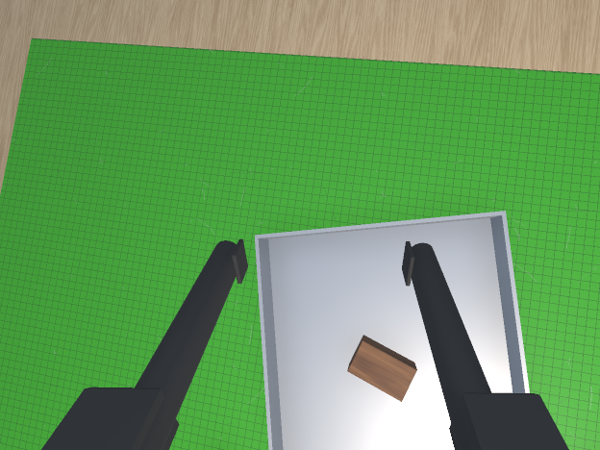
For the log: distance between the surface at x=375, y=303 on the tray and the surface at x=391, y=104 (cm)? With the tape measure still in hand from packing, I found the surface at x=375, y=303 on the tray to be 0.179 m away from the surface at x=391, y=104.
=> 17.9 cm.
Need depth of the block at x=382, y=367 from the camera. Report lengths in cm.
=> 24.3 cm.
